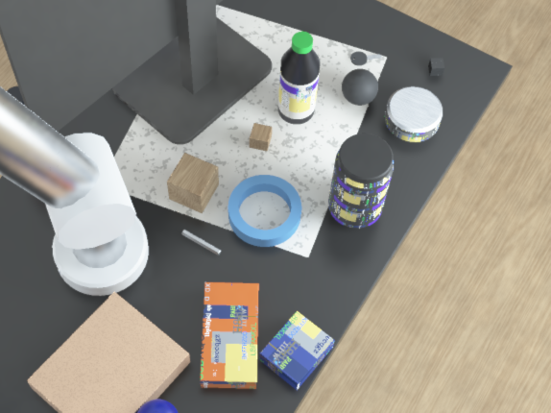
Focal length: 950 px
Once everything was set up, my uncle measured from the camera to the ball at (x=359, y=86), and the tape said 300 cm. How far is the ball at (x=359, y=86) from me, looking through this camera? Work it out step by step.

Depth = 300.0 cm (as stated)
There's nothing to calculate: the depth is 300.0 cm.
